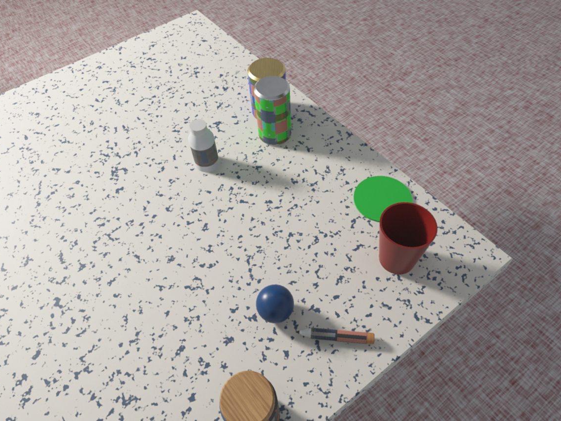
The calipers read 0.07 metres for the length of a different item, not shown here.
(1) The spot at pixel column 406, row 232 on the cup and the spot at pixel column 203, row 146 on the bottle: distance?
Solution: 0.381 metres
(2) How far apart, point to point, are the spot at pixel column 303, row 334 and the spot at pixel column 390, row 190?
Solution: 0.314 metres
